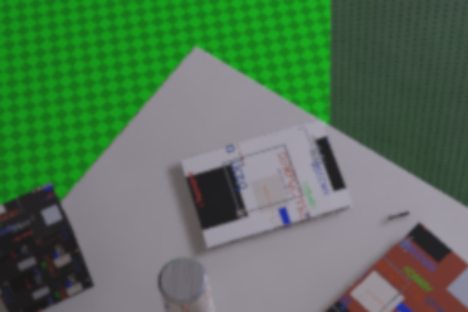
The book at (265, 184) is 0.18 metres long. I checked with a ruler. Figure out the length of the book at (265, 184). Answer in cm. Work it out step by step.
Physical size ≈ 18.0 cm (from the question)
Answer: 18.0 cm
